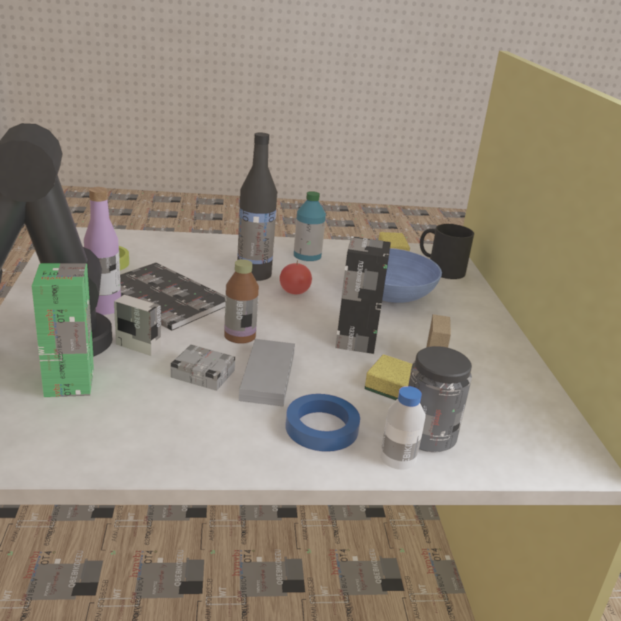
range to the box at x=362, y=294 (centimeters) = 119.8
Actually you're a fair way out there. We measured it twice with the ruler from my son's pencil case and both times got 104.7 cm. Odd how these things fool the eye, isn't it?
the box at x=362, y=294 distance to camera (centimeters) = 104.7
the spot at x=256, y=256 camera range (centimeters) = 126.2
